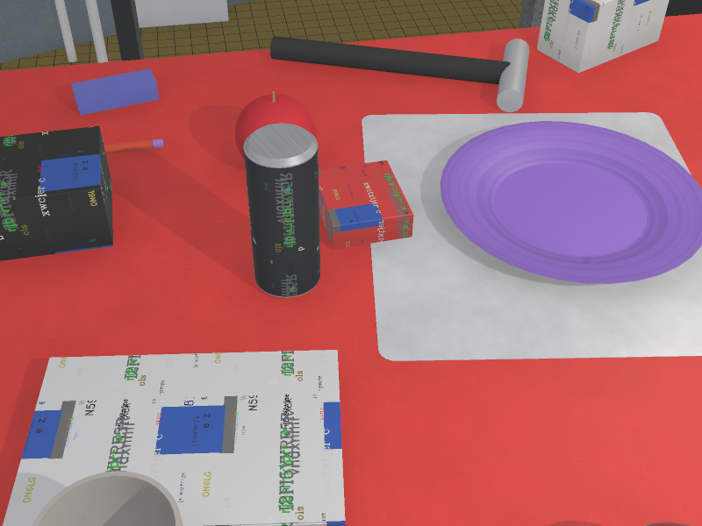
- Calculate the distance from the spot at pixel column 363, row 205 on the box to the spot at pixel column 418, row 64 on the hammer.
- The Euclidean distance from the spot at pixel column 363, row 205 on the box to the spot at pixel column 418, row 64 on the hammer measures 26.1 cm.
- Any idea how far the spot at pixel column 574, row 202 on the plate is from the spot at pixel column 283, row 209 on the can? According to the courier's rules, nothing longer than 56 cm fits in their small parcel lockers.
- A string stretched from the spot at pixel column 574, row 202 on the plate to the spot at pixel column 283, row 209 on the can would measure 29.2 cm.
